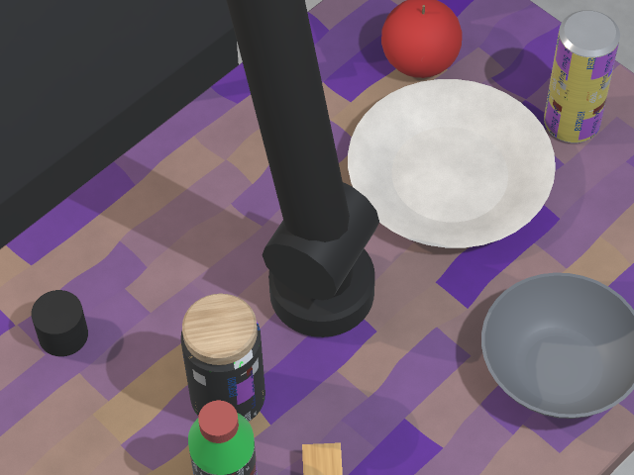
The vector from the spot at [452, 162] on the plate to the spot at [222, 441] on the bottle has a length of 0.4 m.
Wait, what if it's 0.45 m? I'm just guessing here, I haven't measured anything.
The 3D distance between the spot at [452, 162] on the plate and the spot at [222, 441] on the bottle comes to 0.4 m.
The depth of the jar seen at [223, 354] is 1.28 m.
